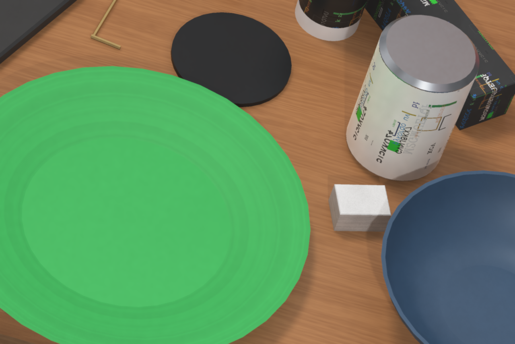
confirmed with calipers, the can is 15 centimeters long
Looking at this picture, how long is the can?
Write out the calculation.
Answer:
Actual size = 15.0 cm (given)
No estimate is needed, so the answer is 15.0 cm.
